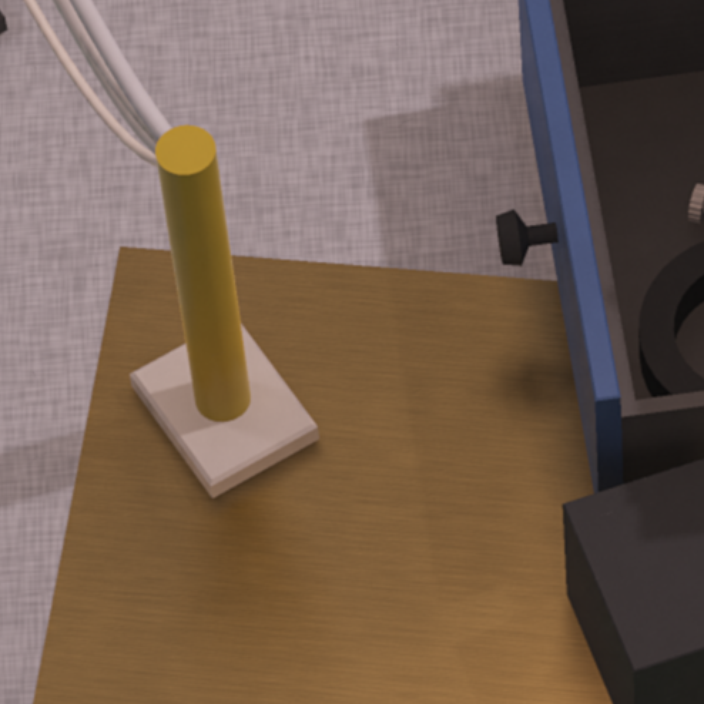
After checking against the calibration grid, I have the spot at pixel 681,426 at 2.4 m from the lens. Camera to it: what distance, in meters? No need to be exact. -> 2.4 m.
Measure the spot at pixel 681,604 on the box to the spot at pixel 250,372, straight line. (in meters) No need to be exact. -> 0.3 m.
